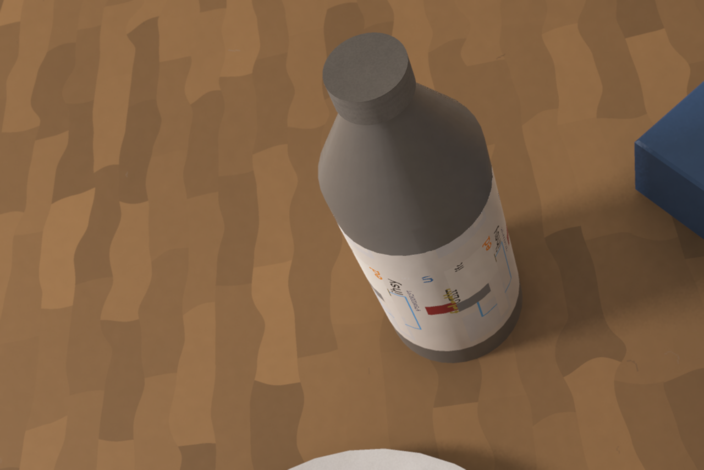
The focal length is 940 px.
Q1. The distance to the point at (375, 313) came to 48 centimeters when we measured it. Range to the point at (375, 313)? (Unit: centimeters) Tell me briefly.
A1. Using the given value, 48 cm.

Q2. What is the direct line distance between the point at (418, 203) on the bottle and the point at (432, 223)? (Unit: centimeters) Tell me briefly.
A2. Straight line: 1 cm.

